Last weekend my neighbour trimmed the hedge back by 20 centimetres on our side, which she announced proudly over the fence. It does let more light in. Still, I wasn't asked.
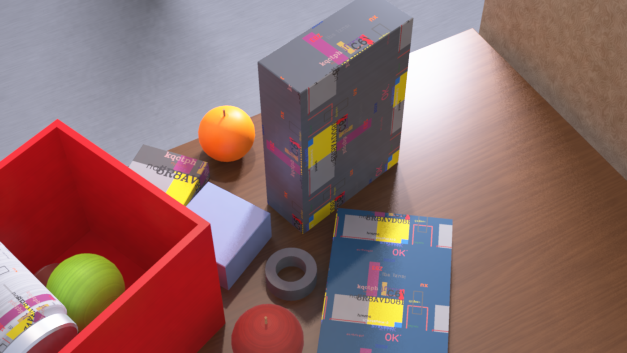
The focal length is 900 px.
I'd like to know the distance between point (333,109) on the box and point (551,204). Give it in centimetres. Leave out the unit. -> 29.8
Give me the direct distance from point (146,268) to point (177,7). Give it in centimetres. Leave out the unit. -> 155.5
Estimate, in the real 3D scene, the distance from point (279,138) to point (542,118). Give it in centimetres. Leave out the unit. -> 37
